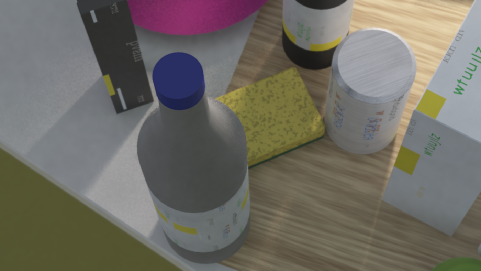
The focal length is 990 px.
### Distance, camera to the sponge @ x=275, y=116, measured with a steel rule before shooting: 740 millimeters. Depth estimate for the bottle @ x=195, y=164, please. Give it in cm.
55.4 cm

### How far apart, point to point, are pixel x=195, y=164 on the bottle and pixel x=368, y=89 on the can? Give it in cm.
15.6 cm

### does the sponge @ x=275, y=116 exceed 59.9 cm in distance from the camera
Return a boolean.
true

